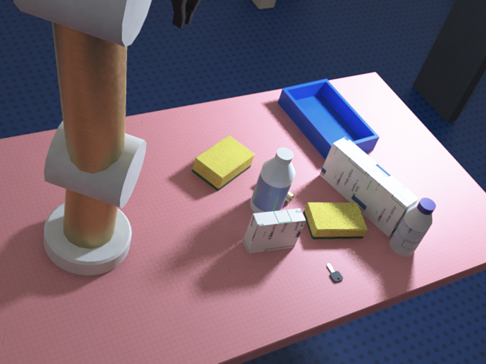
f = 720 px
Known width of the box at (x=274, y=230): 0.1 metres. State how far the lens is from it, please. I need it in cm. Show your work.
Physical span ≈ 10.0 cm (from the question)
Opposite edges: (245, 234), (303, 227)
Span in the image = √((303 - 245)² + (234 - 227)²) = 58 px
Depth = focal length · physical span / span in the image = 720 · 10.0 / 58 = 124.1 cm
